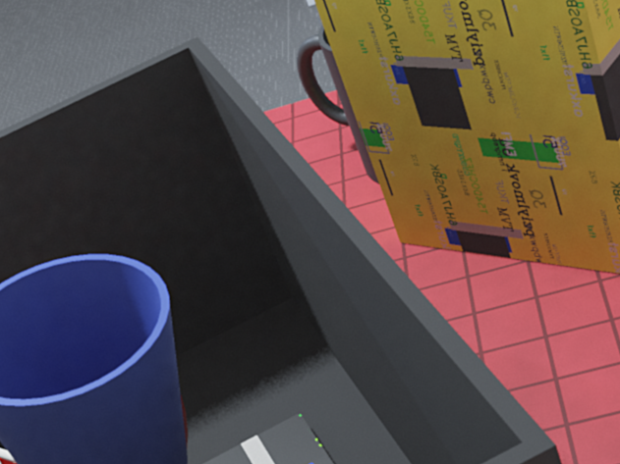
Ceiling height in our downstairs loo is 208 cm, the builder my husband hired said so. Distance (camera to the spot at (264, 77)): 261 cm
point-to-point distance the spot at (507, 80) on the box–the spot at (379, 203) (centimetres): 19
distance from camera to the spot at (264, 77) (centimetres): 261
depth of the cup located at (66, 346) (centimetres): 58
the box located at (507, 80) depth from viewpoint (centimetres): 71
